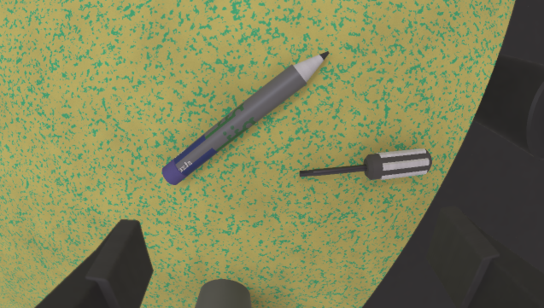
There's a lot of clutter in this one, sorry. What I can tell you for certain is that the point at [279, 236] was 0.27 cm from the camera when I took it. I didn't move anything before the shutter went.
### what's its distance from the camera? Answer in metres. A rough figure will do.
It looks closer to 0.27 m, so I'd double-check that 0.27 cm.

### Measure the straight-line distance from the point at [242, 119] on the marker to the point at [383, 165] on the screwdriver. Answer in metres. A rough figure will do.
Around 0.11 m.

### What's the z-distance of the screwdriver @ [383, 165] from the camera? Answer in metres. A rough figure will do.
Around 0.22 m.

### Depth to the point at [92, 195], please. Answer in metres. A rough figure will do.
Around 0.24 m.

